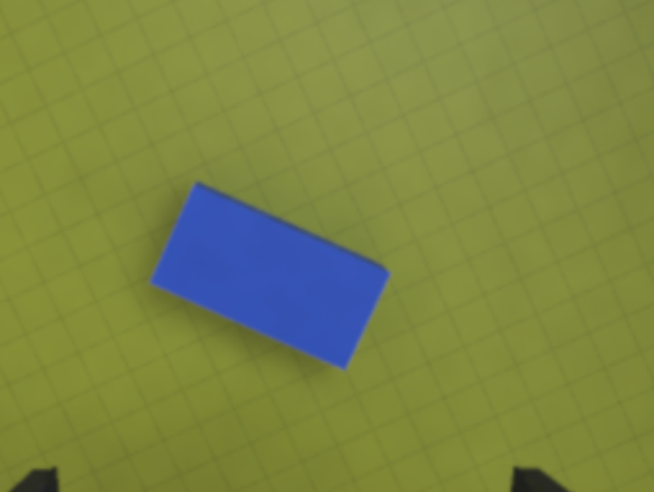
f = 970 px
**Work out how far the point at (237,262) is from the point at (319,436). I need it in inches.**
2.5

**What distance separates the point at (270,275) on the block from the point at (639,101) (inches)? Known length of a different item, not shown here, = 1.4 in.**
4.6

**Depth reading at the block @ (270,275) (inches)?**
10.4

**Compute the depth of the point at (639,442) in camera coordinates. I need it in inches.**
11.8

